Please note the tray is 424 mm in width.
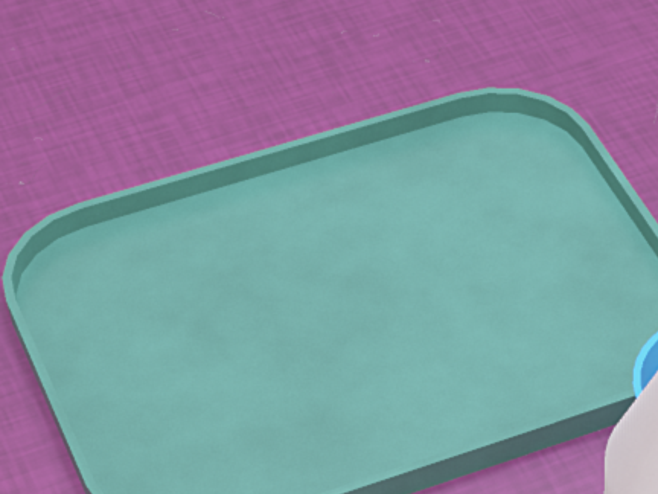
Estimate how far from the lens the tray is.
The camera is 1582 mm from the tray.
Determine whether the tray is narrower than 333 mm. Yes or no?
No.
